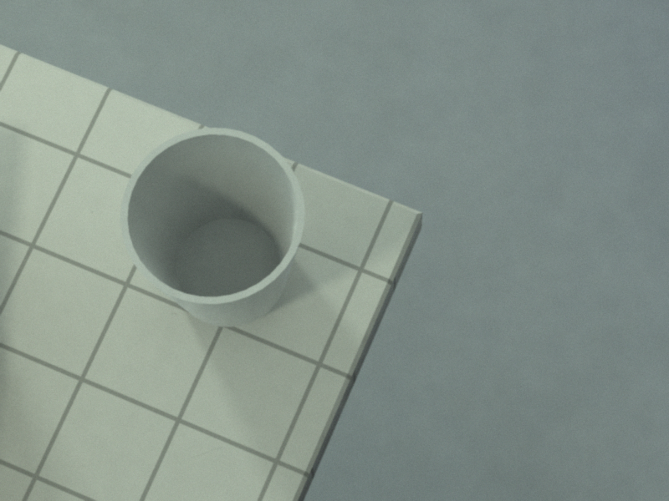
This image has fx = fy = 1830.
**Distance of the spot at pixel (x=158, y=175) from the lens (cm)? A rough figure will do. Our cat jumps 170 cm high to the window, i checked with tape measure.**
78 cm

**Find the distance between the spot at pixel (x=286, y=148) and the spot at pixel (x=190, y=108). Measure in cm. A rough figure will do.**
10 cm

